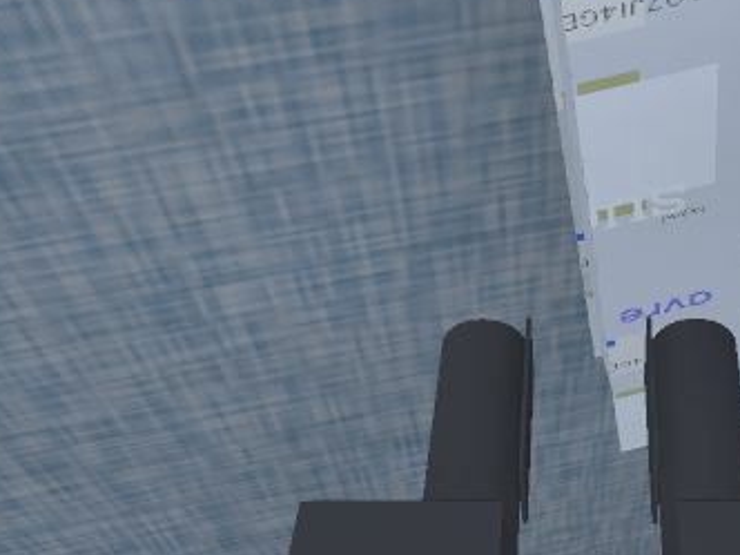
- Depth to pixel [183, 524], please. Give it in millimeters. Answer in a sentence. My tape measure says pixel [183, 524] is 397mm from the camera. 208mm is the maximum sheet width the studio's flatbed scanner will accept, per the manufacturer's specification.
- Measured from the camera, pixel [183, 524] is 397mm away.
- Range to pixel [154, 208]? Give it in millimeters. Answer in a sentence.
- The camera is separated from pixel [154, 208] by 258mm.
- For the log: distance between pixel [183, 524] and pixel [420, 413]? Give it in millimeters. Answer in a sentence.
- Going straight from pixel [183, 524] to pixel [420, 413] covers 92mm.
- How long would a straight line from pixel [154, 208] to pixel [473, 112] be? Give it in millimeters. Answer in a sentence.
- Measured point to point, pixel [154, 208] and pixel [473, 112] are 69mm apart.
